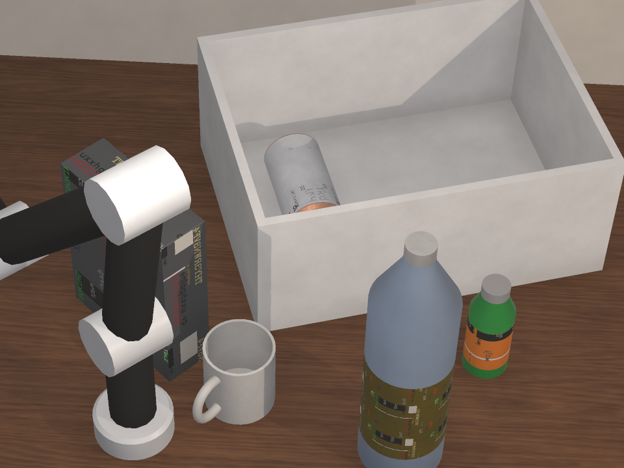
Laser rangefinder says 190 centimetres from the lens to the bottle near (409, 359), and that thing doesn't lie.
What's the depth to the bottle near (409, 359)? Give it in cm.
190 centimetres.

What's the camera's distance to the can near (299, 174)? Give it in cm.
232 centimetres.

